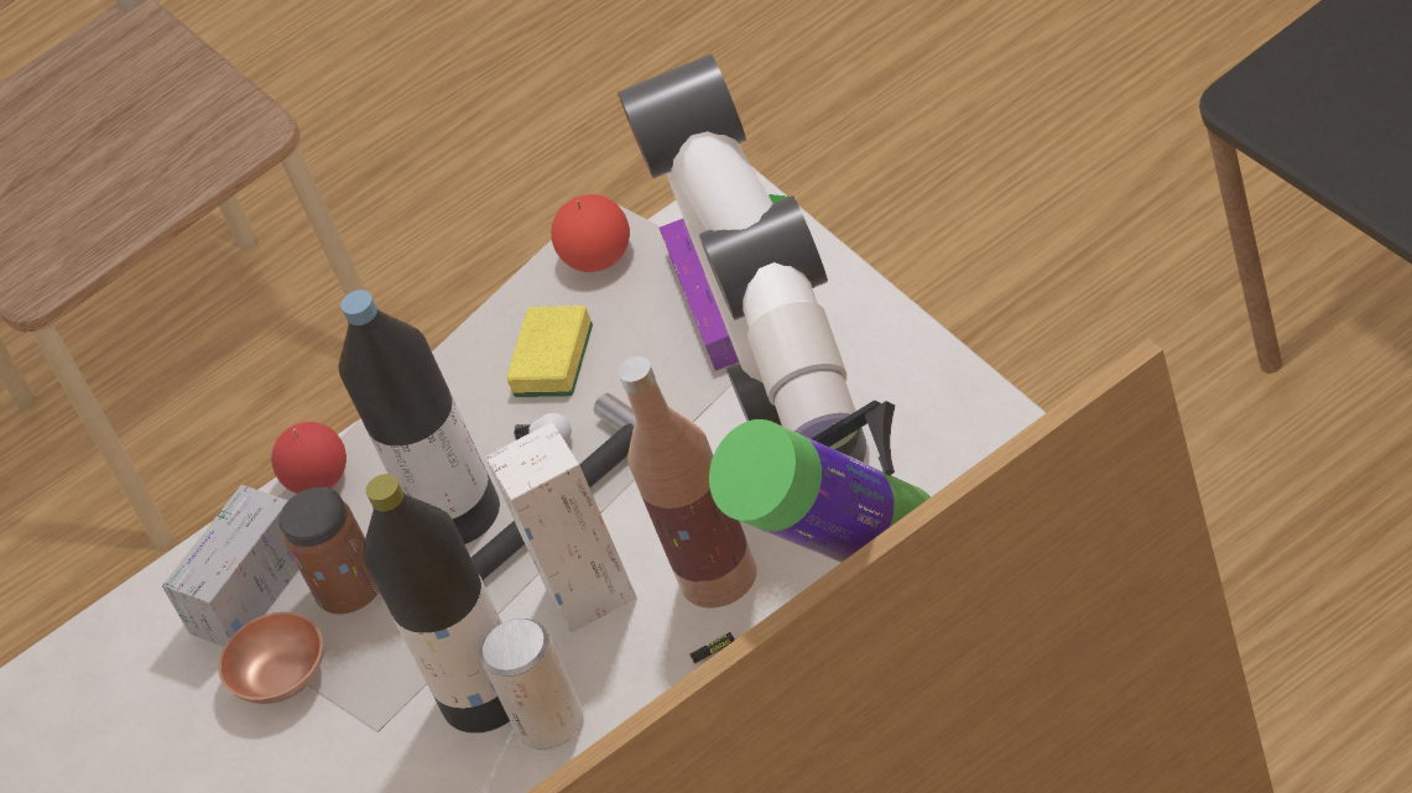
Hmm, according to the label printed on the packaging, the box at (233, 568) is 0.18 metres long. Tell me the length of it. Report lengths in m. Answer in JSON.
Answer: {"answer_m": 0.18}
